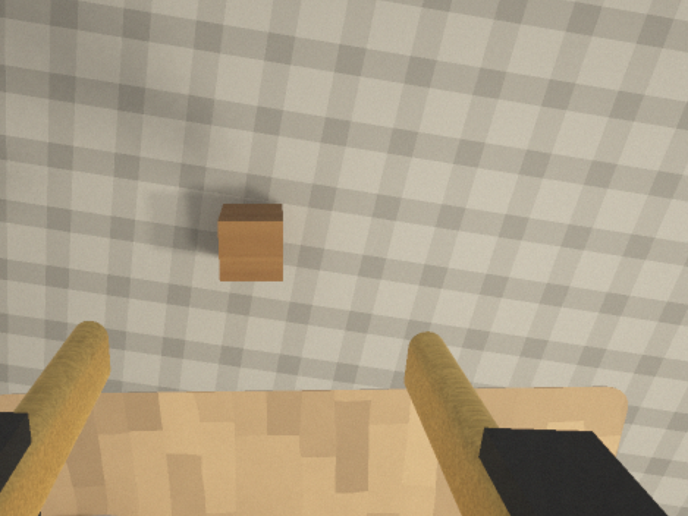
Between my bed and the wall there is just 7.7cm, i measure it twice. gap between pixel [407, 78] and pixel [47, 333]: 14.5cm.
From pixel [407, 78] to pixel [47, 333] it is 14.5cm.
